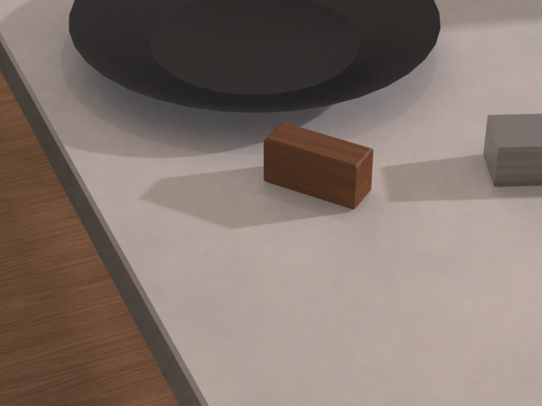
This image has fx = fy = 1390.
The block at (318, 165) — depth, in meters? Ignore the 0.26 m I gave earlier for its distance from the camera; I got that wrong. Approximately 0.672 m.
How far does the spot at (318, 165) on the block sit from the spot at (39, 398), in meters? Close to 1.082 m.
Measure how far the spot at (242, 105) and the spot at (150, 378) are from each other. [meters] Looks like 1.027 m.
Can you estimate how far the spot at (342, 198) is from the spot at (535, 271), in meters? My estimate is 0.1 m.
